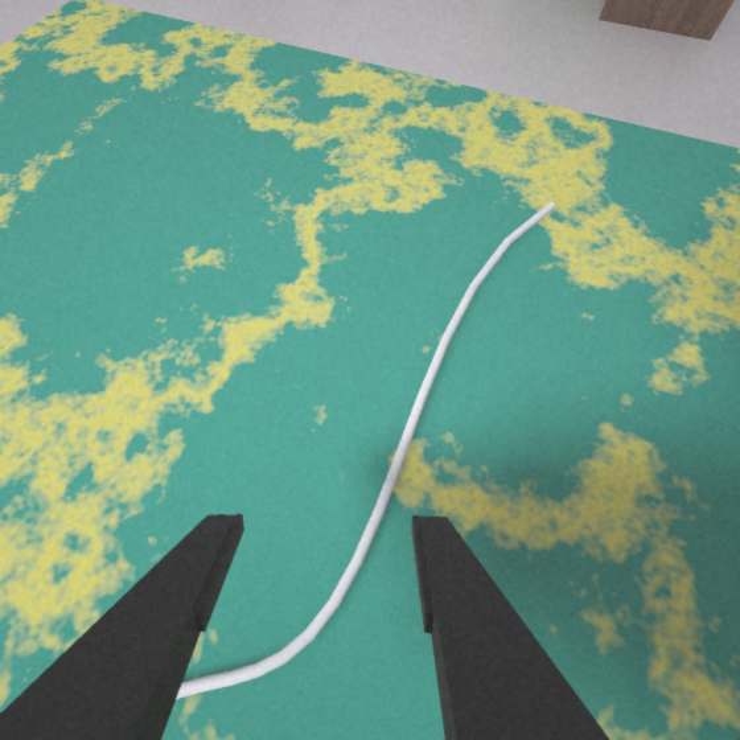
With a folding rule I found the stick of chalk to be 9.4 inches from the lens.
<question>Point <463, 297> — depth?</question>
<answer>Looks like 7.7 inches.</answer>
